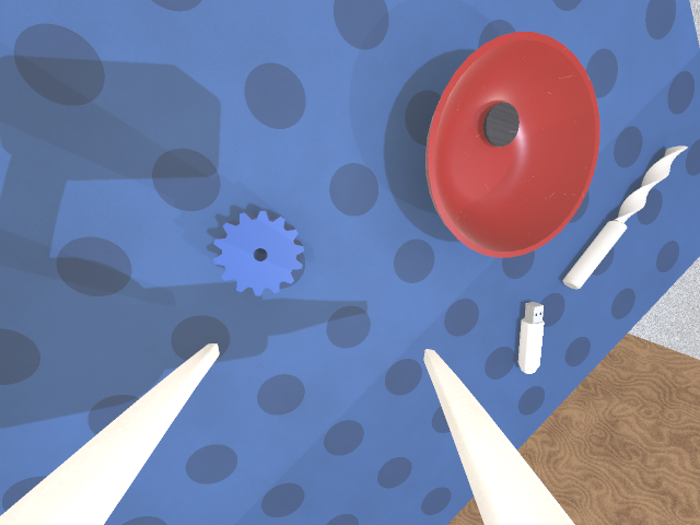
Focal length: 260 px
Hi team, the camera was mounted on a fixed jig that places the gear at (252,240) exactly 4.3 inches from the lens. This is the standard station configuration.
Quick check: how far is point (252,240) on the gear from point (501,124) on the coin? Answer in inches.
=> 5.5 inches
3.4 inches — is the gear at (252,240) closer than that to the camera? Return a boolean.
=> False
